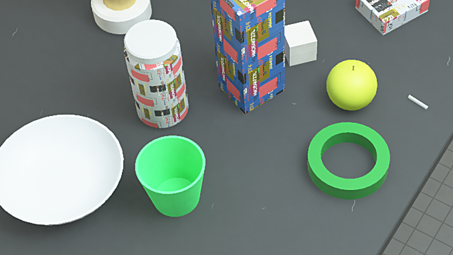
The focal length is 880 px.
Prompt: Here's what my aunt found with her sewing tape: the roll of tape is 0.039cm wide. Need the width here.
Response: 0.039cm can't be right. It looks like about 10.7cm.

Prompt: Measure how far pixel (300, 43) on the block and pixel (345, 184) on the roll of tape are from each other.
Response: 23.7cm

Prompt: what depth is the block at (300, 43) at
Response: 127cm

